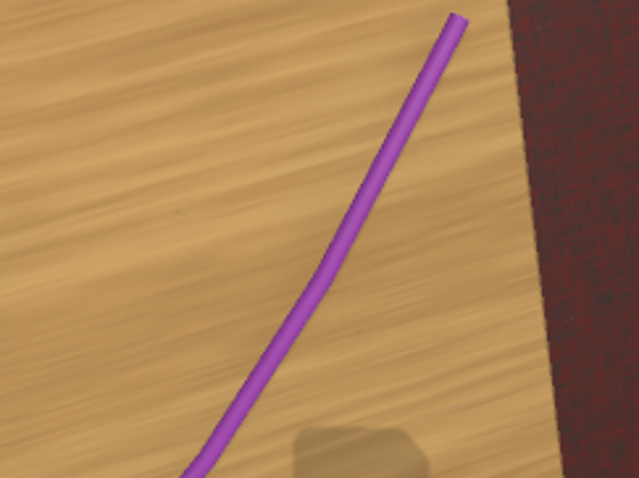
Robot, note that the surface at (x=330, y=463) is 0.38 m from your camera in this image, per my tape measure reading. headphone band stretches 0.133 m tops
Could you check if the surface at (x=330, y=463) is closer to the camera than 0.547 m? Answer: yes
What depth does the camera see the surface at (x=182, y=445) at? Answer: roughly 0.354 m
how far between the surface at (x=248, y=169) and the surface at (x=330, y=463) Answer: roughly 0.122 m
